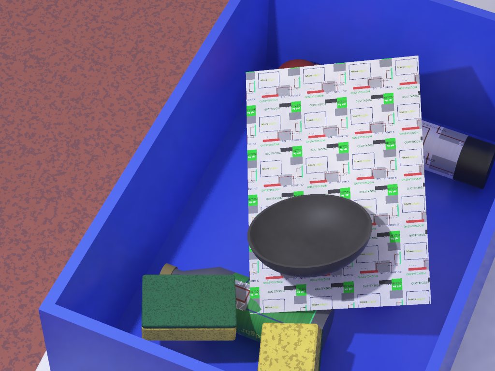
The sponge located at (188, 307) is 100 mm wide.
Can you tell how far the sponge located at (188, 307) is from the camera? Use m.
2.05

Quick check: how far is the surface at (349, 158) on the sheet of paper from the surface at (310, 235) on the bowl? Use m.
0.14

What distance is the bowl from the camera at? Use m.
2.11

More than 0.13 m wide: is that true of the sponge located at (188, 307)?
No.

